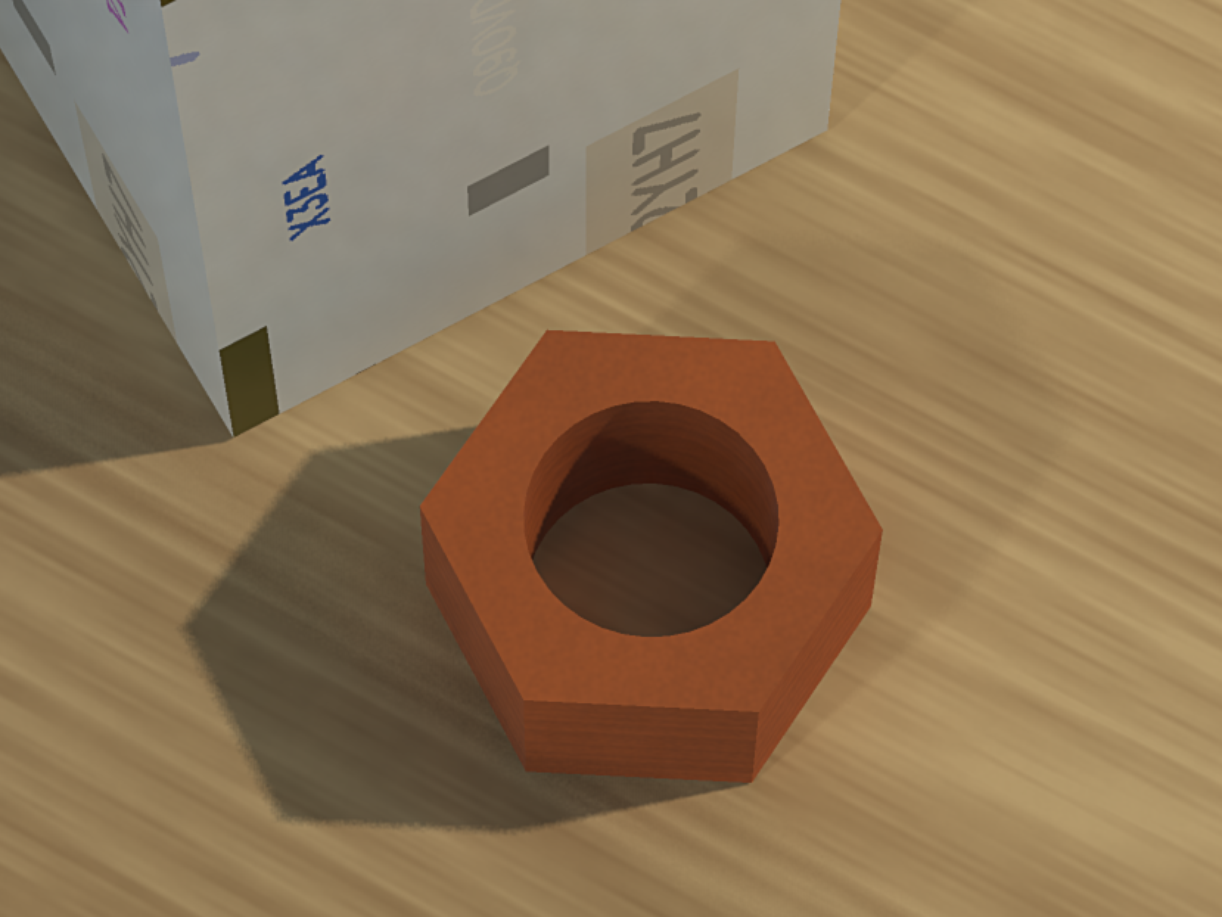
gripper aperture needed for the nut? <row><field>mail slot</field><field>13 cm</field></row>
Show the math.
Depth ≈ 46.2 cm
Endpoints: (423, 544), (876, 567)
Size in the image = √((876 − 423)² + (567 − 544)²) = 454 px
Focal length ≈ 4800 px
Actual size = depth × size in the image ÷ focal length = 46.2 × 454 ÷ 4800 = 4.4 cm
